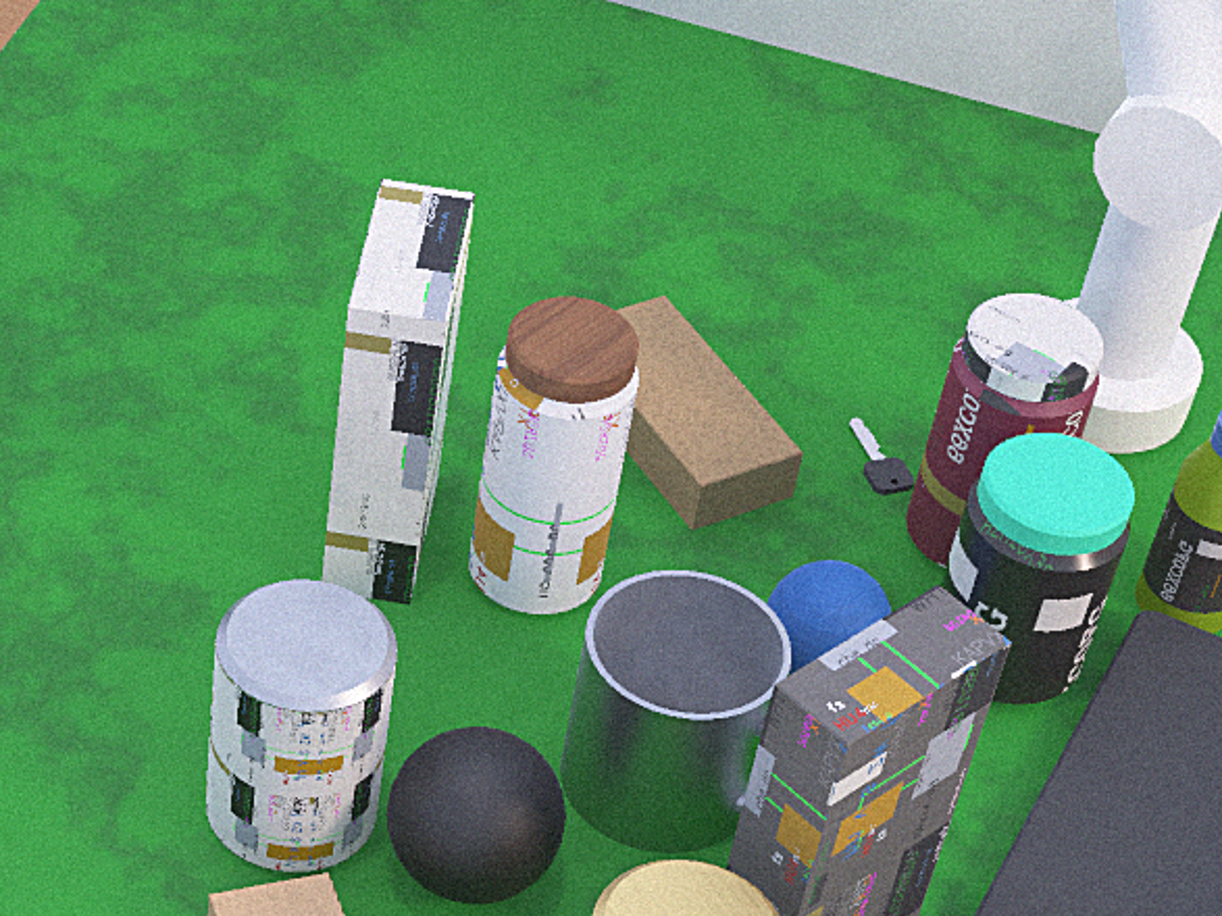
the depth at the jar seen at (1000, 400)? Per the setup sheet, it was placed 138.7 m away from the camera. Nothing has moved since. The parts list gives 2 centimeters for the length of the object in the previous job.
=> I think there's been a mix-up: it looks like 138.7 centimeters, not 138.7 m.
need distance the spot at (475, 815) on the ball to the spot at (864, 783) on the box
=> 16.3 centimeters
